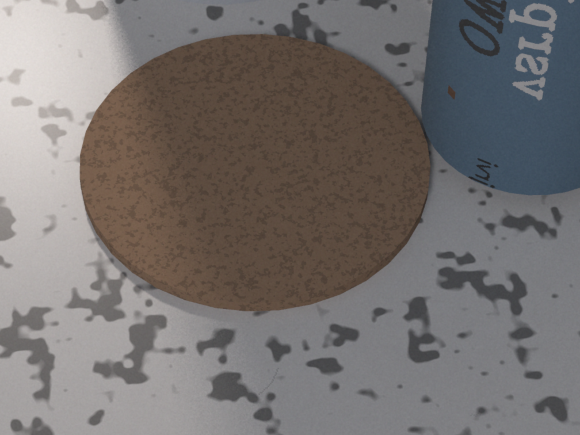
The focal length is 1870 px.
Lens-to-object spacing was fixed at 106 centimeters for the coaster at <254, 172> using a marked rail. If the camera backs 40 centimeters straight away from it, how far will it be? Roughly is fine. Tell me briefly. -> It works out to 146 centimeters.
